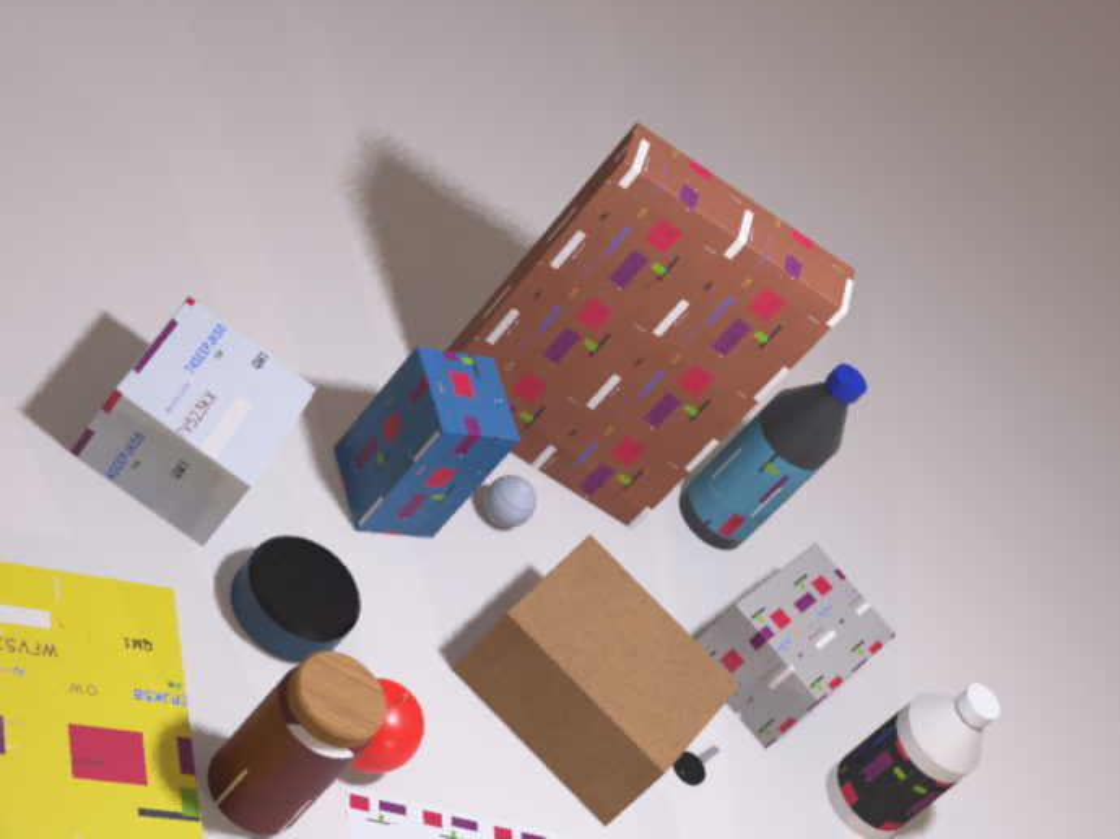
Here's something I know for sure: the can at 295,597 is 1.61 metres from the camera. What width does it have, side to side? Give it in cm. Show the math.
Distance ~ 161.0 cm, as given
Opposite edges: (247, 558), (342, 638)
Apparent size = sqrt((342 - 247)**2 + (638 - 558)**2) = 124 px
Focal length ~ 2400 px
Actual size = distance * apparent size / focal length = 161.0 * 124 / 2400 = 8.3 cm
